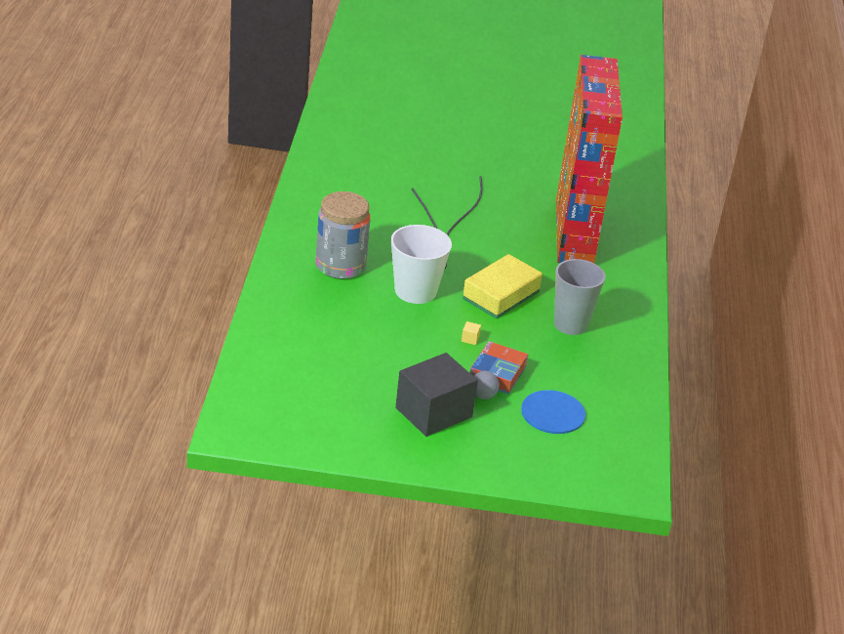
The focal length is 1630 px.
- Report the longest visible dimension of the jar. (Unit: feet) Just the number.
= 0.4
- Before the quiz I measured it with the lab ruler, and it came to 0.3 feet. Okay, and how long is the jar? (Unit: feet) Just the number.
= 0.3
